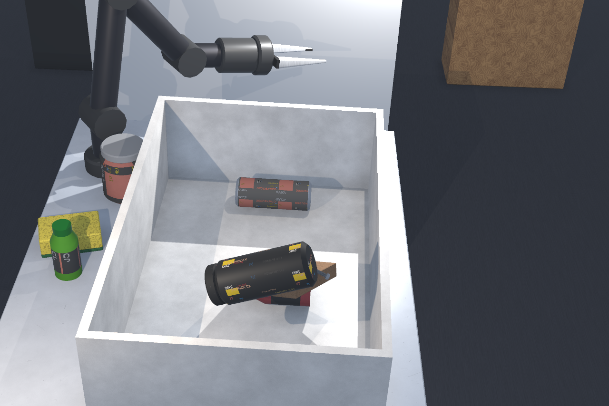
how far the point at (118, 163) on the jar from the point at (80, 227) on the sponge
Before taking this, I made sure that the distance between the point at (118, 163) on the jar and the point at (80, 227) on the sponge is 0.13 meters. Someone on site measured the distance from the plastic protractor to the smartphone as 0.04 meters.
0.13 meters.
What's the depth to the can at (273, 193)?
1.57 meters.
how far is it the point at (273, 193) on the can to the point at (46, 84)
1.9 meters.
